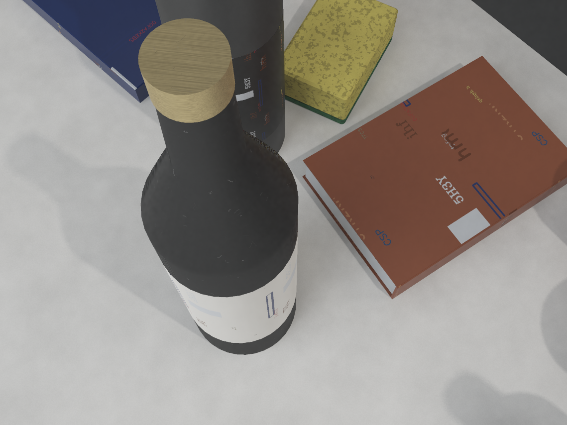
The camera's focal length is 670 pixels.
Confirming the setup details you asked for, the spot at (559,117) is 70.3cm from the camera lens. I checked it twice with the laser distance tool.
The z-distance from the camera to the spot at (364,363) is 60.5cm.
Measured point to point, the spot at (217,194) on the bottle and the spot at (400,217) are 30.8cm apart.
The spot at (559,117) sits 70.3cm from the camera.
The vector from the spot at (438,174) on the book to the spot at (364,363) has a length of 19.2cm.
